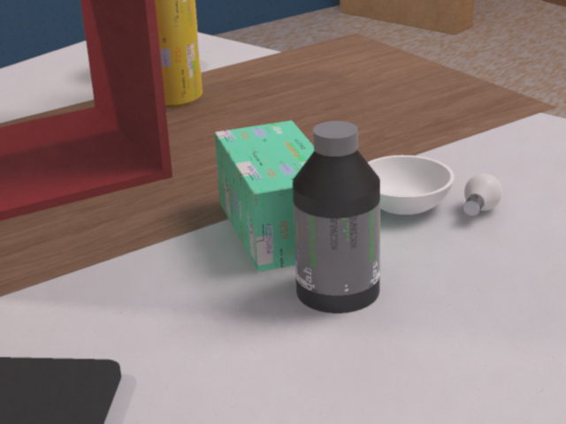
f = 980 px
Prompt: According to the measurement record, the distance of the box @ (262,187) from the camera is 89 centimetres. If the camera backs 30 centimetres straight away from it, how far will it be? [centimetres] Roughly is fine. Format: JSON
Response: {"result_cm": 119}

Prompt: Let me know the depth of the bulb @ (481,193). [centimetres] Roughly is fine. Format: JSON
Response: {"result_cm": 99}

